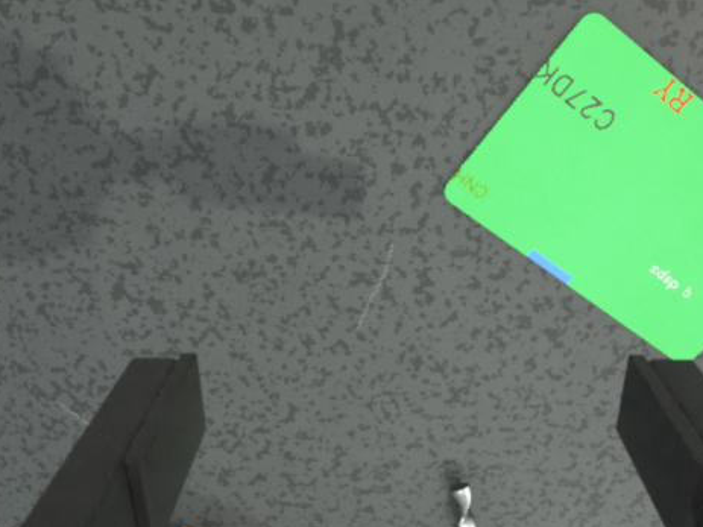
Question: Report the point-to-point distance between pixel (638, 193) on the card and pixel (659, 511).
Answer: 90 mm.

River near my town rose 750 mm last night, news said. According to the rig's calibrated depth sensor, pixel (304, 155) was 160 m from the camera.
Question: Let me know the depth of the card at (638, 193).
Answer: 152 mm.

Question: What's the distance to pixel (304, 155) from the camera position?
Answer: I think there's been a mix-up: it looks like 156 mm, not 160 m.

